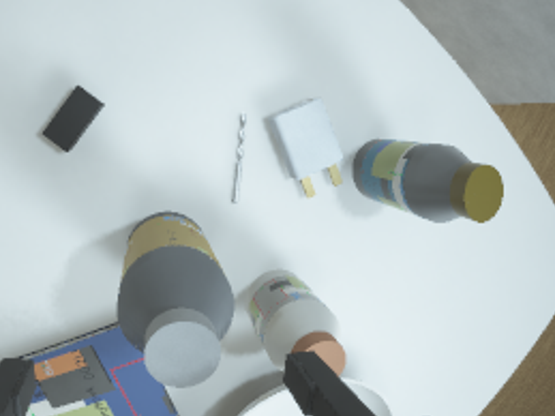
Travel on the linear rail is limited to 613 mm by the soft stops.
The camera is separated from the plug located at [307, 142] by 302 mm.
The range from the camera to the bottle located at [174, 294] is 183 mm.
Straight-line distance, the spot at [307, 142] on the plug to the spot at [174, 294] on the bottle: 156 mm.
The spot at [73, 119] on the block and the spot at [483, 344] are 416 mm apart.
